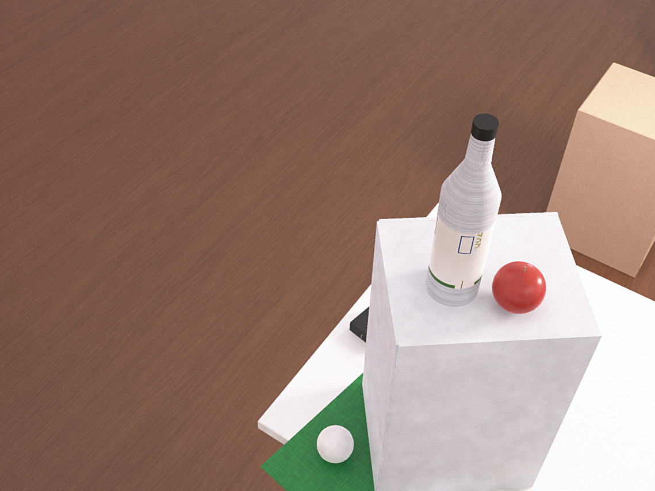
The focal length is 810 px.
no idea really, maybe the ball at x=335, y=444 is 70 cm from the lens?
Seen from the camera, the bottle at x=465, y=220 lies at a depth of 100.6 cm.
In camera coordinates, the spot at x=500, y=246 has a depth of 121.3 cm.
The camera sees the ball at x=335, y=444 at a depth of 143.3 cm.
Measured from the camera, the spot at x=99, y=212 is 308.3 cm away.
